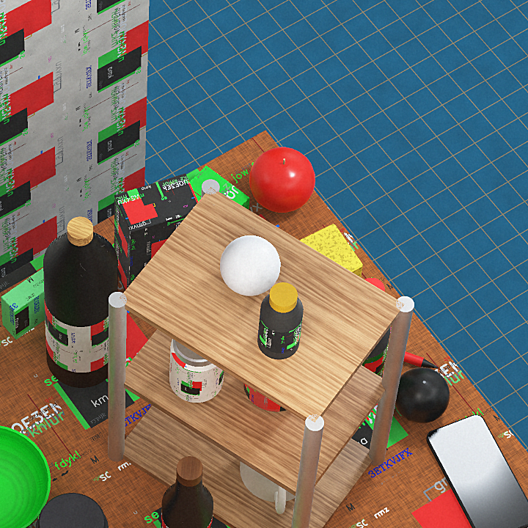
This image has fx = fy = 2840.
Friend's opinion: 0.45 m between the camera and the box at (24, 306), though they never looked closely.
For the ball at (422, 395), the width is 0.06 m.
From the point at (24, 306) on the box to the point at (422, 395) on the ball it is 0.5 m.
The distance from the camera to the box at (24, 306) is 3.49 m.
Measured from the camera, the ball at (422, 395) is 3.44 m away.
